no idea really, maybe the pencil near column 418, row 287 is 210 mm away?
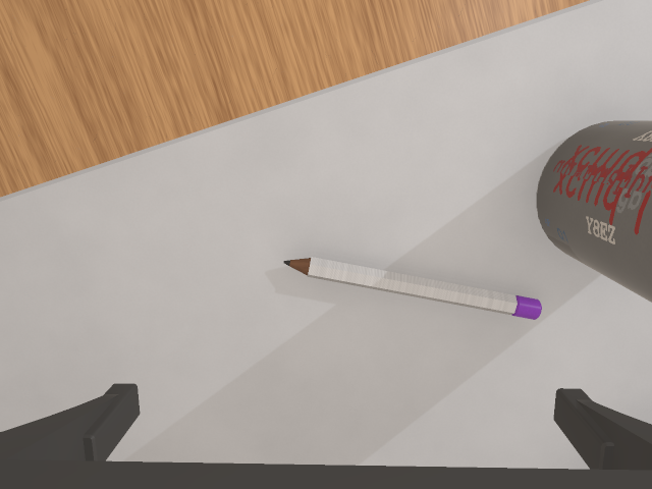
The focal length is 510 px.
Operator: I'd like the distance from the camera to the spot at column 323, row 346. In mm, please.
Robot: 261 mm
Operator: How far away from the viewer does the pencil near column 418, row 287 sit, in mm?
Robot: 243 mm
